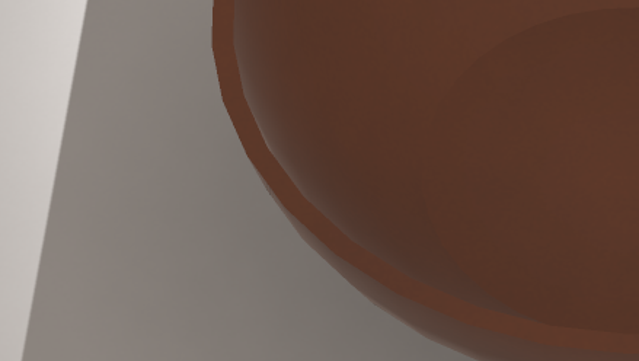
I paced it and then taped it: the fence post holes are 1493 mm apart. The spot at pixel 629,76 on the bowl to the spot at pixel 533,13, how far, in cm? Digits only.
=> 1.9
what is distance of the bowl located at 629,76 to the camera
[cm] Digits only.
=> 43.5
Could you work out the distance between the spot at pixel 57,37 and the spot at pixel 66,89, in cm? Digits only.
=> 1.1
